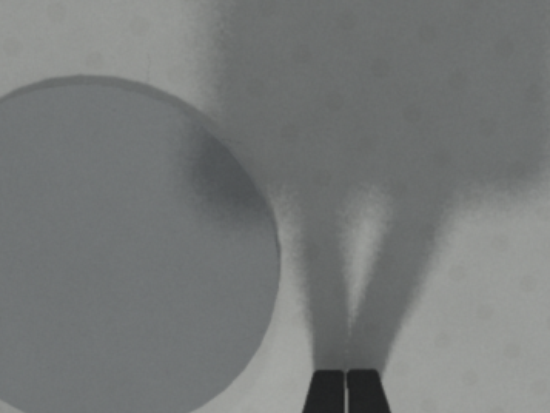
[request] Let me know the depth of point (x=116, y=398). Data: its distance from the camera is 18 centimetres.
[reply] 18 centimetres.
